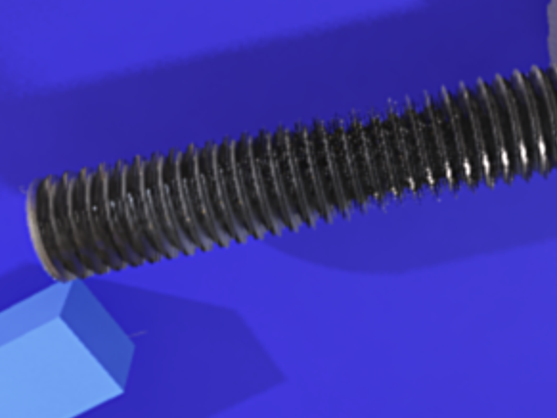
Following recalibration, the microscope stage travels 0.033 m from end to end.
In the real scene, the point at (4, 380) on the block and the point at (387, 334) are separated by 0.07 m, point to point.
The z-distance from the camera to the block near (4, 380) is 0.16 m.
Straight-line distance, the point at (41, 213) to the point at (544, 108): 0.07 m.
